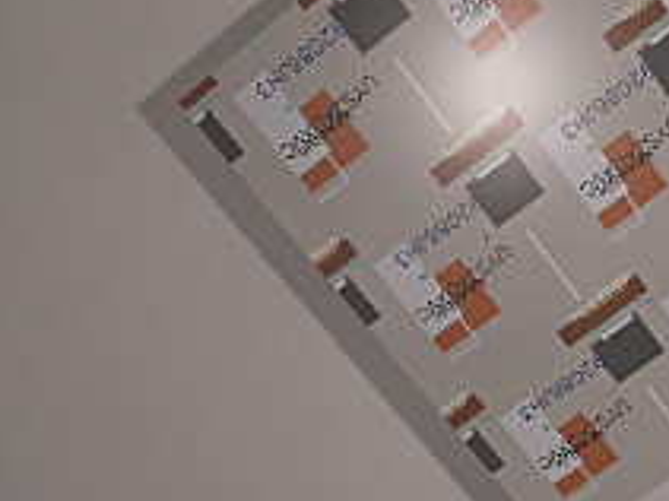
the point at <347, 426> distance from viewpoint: 41.5 cm
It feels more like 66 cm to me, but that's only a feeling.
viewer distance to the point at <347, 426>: 41.5 cm
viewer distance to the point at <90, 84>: 40 cm
